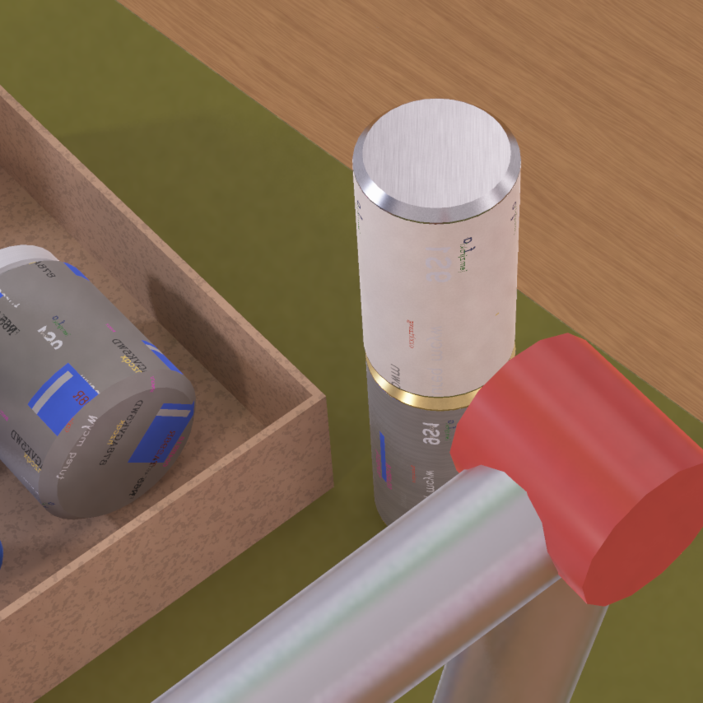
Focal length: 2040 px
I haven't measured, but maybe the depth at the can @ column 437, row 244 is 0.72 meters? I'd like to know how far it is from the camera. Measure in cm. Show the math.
Actual size ≈ 6.4 cm
Edges: (358, 248), (517, 248)
Size in the image = 517 - 358 = 159 px
Distance from the camera = focal length × actual size / size in the image = 2040 × 6.4 / 159 = 82.1 cm
